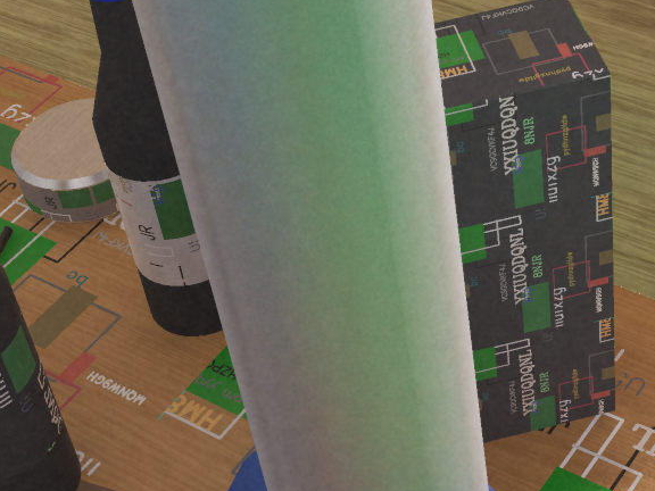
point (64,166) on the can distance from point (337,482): 473 millimeters
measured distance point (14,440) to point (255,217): 353 millimeters
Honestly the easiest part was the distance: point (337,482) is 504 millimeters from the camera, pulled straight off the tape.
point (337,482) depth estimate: 504 millimeters
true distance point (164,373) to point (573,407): 223 millimeters
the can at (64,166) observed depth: 931 millimeters
